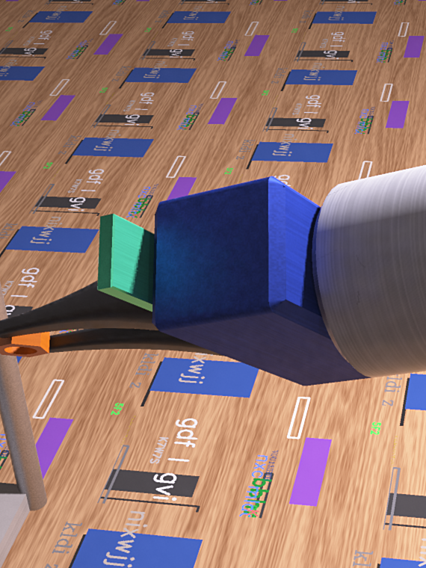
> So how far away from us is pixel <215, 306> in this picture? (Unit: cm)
about 36.5 centimetres
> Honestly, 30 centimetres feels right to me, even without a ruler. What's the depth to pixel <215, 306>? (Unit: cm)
about 36.5 centimetres
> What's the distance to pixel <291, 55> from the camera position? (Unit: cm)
about 147.1 centimetres
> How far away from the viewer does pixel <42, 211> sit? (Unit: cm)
about 118.7 centimetres
